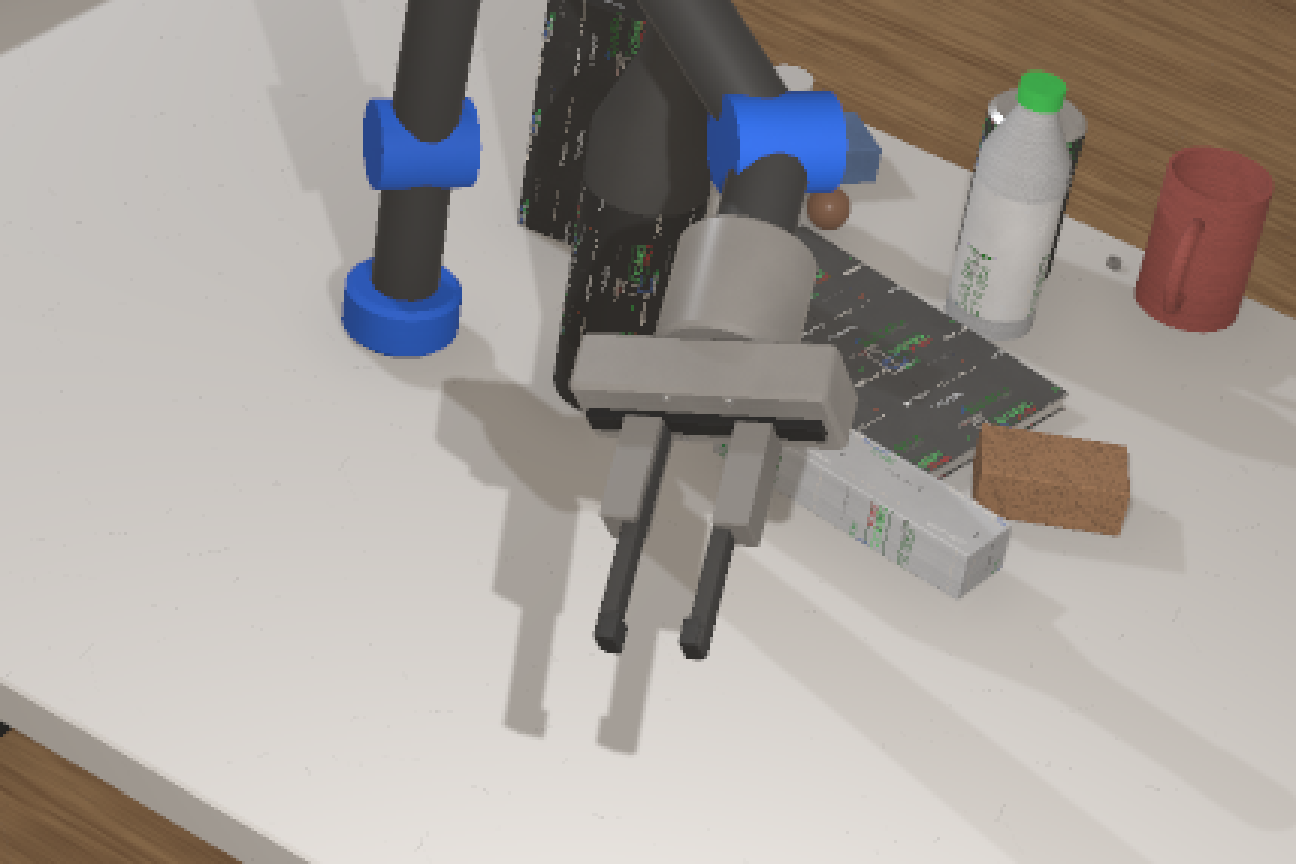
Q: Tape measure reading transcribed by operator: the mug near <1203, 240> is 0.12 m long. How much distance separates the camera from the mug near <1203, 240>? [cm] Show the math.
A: Physical span = 12.0 cm (as stated)
Endpoints: (1177, 328), (1228, 151)
Span in pixels = √((1228 - 1177)² + (328 - 151)²) = 184 px
Focal length ≈ 3340 px
Distance = focal length · physical span / span in pixels = 3340 · 12.0 / 184 = 217.8 cm
